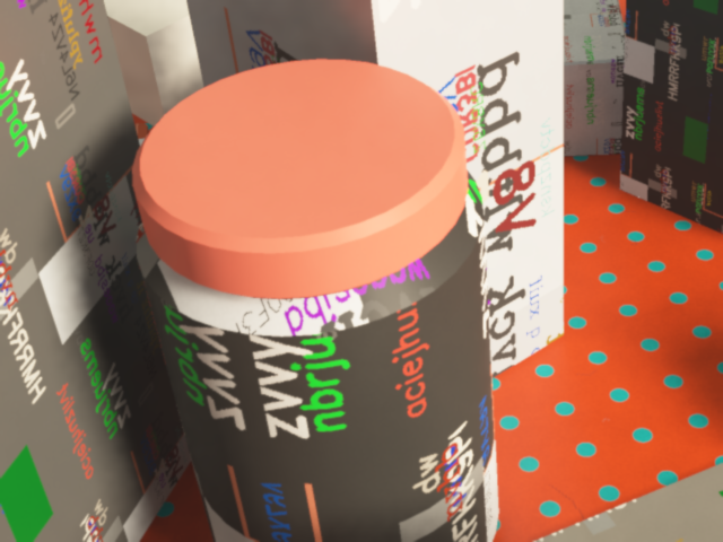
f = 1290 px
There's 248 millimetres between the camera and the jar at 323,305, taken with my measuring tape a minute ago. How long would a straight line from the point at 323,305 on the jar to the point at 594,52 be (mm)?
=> Straight line: 225 millimetres.
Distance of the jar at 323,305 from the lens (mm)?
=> 248 millimetres, going by the figure you gave.
